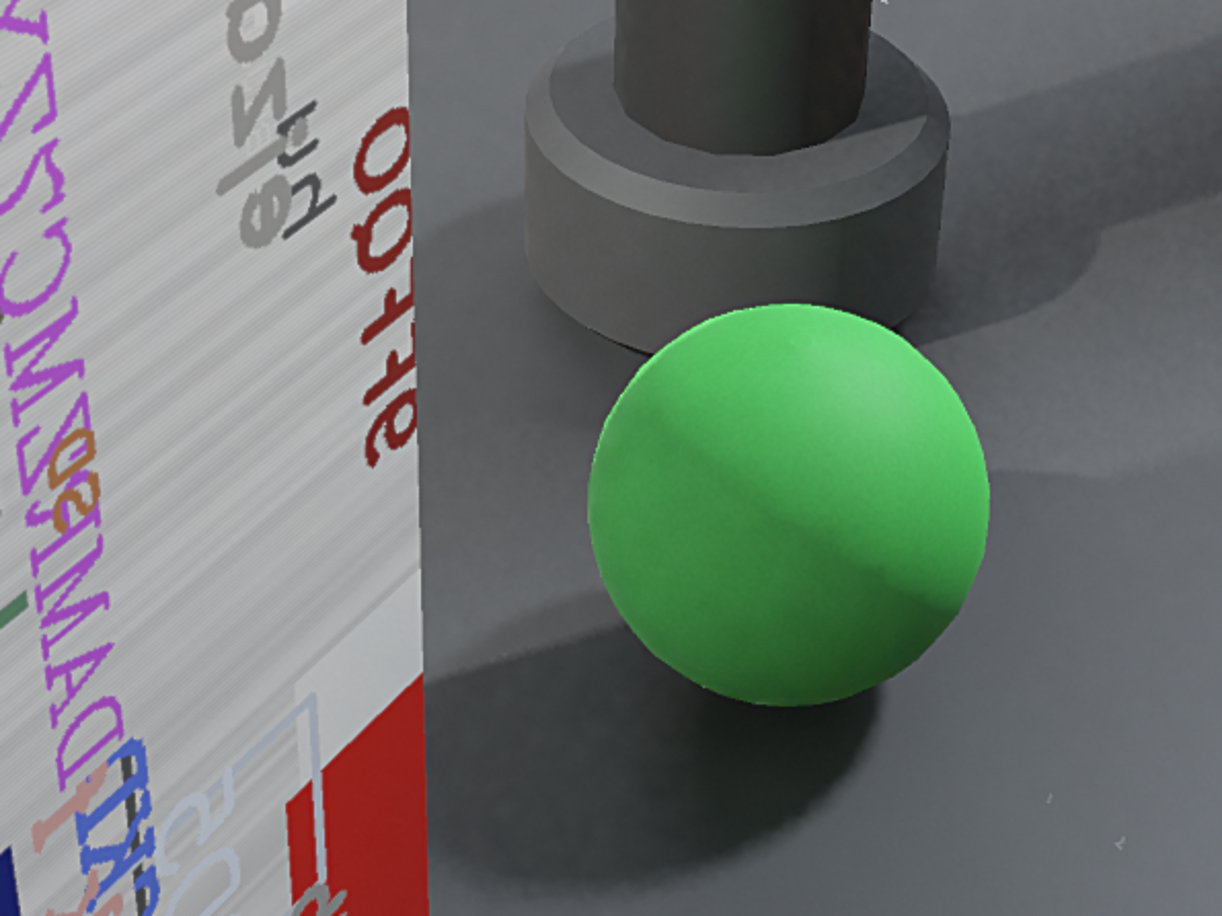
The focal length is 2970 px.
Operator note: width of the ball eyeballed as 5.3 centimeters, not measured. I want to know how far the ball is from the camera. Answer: 39.2 centimeters
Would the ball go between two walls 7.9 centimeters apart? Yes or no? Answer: yes
